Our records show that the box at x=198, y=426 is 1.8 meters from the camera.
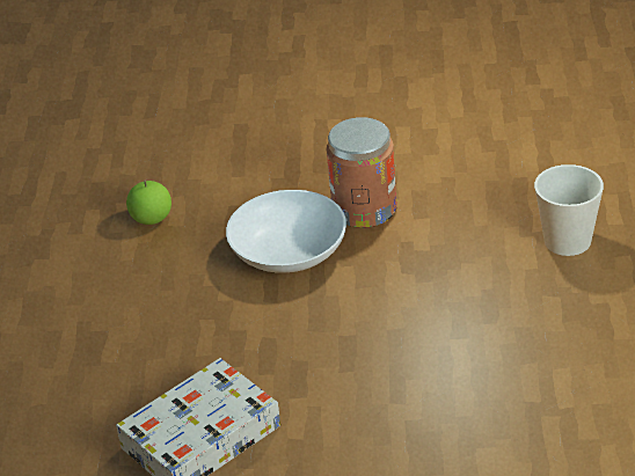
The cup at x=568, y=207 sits 2 meters from the camera.
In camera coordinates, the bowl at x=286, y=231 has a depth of 2.1 meters.
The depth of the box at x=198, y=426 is 1.8 meters.
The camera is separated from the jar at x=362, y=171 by 2 meters.
